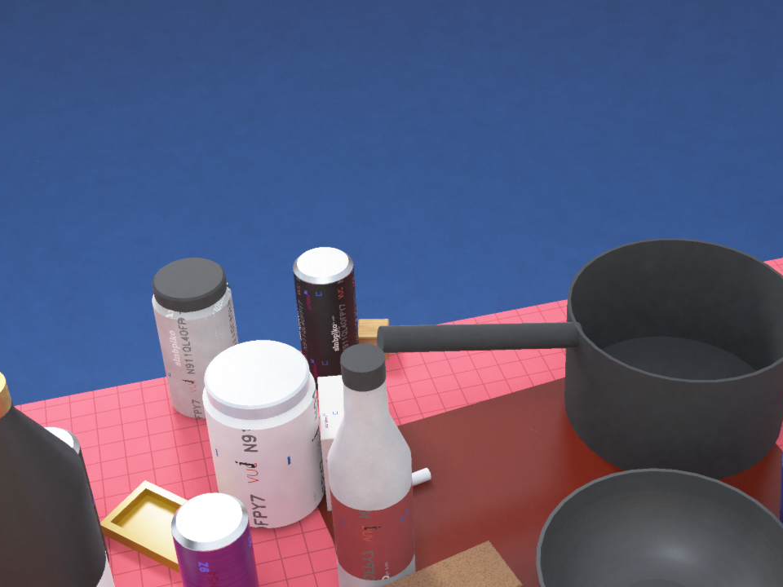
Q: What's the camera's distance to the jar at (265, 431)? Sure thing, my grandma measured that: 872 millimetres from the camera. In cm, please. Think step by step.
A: Depth: about 87.2 cm (given)
So the depth is 87.2 cm.
